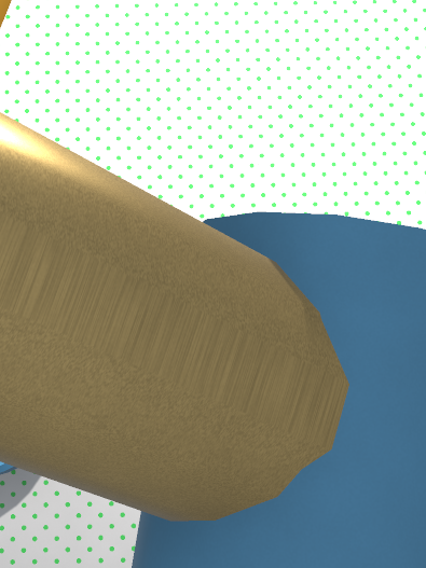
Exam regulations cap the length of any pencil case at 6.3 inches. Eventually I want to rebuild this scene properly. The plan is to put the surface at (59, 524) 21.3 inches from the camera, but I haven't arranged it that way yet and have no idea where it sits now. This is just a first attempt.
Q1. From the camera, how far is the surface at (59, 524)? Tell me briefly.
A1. Estimated at 28.2 inches.

